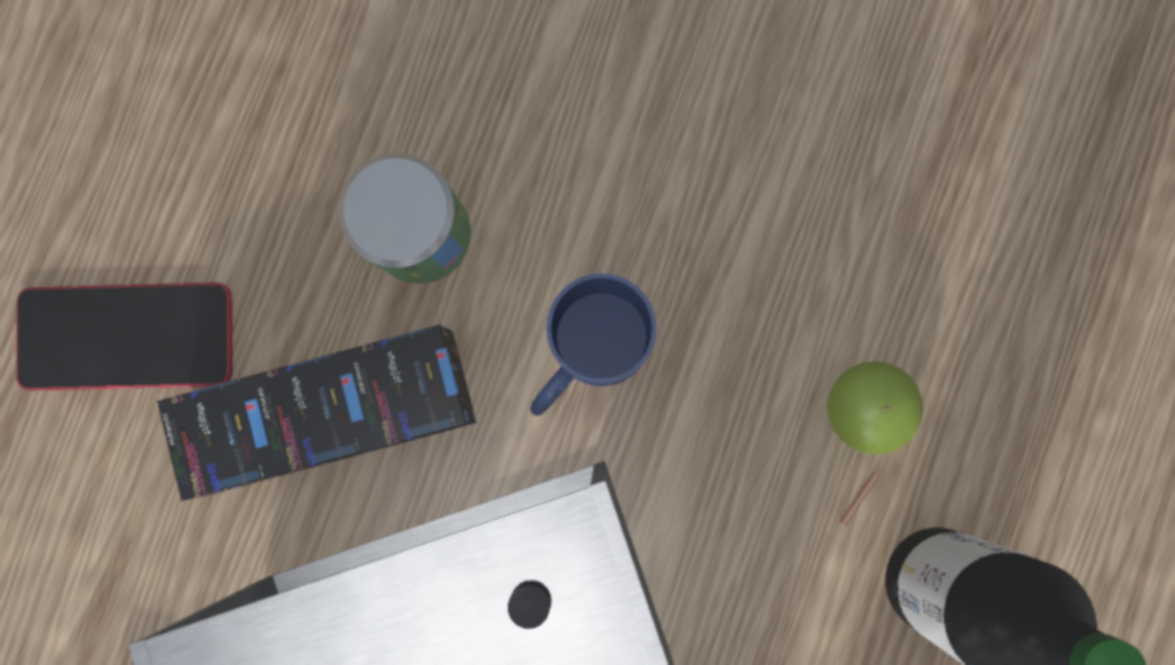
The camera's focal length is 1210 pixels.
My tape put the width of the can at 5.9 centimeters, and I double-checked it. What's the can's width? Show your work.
Physical size ≈ 5.9 cm (as stated)
Answer: 5.9 cm
